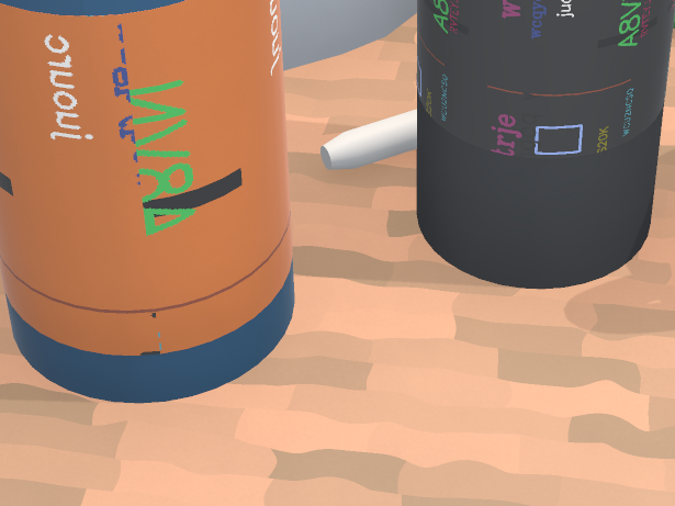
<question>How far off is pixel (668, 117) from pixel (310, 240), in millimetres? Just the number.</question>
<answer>110</answer>
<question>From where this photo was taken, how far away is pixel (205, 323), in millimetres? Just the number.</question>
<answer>401</answer>
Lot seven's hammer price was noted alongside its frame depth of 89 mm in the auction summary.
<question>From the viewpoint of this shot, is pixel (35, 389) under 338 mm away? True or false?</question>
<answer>False.</answer>
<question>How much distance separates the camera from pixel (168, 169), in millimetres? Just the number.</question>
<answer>371</answer>
